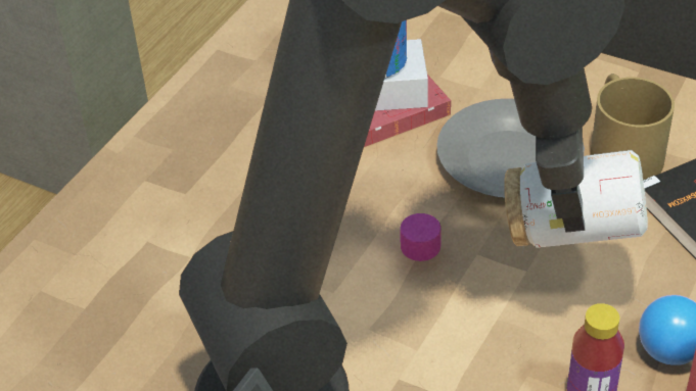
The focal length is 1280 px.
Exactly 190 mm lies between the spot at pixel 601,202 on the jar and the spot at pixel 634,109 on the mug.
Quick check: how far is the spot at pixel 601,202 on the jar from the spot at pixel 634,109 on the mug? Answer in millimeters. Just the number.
190
